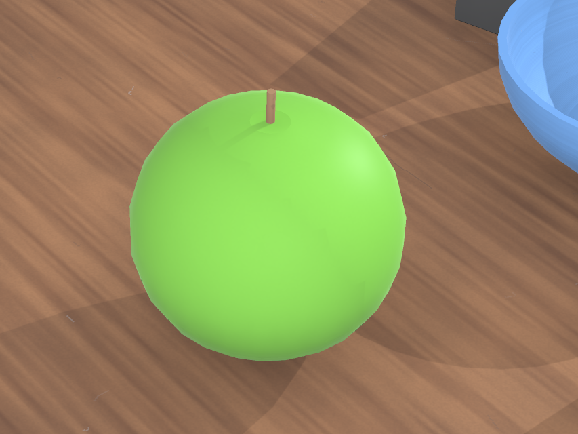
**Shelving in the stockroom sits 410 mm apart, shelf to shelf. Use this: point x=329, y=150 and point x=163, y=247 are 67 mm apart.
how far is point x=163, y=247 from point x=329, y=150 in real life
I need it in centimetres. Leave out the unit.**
6.7

